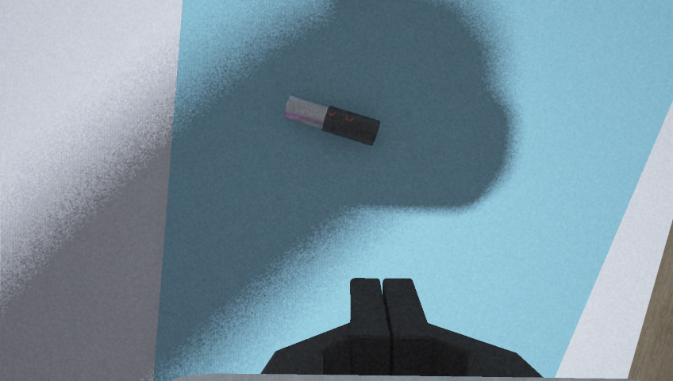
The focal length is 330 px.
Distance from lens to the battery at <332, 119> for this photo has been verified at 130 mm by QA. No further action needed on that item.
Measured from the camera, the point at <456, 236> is 149 mm away.
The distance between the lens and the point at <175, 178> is 151 mm.
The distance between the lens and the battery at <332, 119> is 130 mm.
